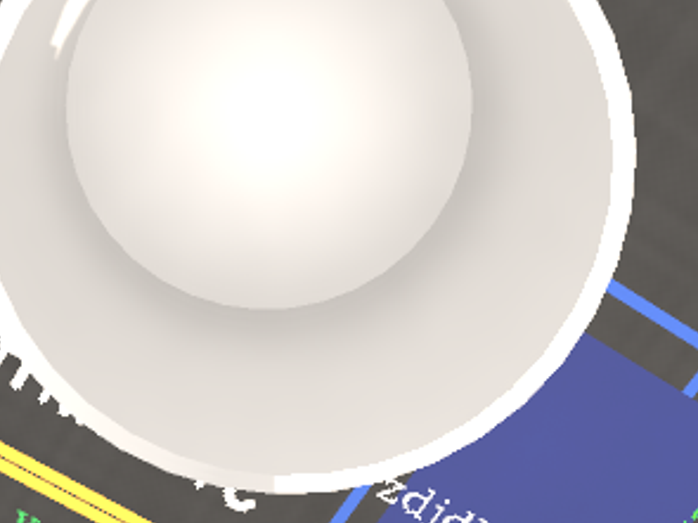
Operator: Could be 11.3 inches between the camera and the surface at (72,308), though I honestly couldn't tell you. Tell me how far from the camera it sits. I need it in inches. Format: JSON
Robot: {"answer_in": 5.9}
